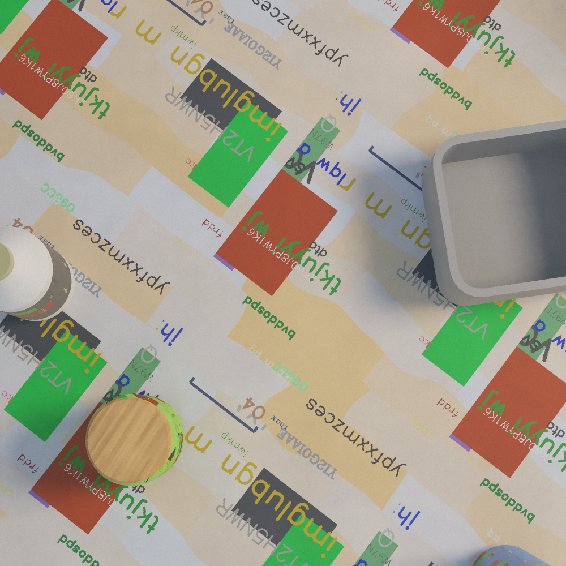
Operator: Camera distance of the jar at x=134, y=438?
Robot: I'd say 92.6 cm.
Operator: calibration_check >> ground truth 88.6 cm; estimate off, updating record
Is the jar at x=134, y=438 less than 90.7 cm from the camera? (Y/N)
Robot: Y
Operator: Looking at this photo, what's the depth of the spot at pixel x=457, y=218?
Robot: 99.9 cm from the camera.
